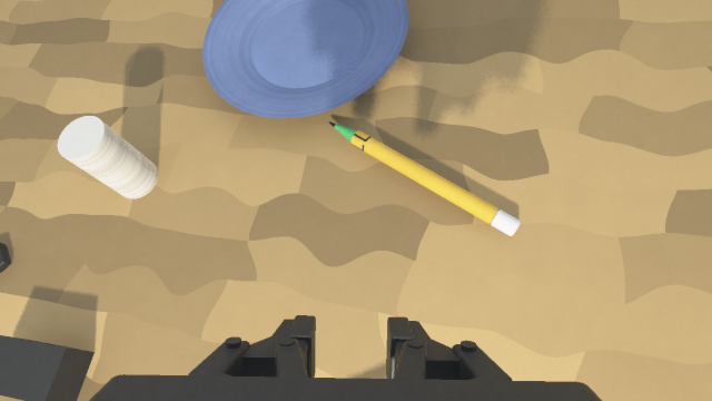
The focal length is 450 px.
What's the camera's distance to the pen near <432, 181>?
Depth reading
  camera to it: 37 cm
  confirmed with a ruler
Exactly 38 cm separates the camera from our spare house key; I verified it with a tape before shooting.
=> 37 cm
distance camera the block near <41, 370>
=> ~34.3 cm
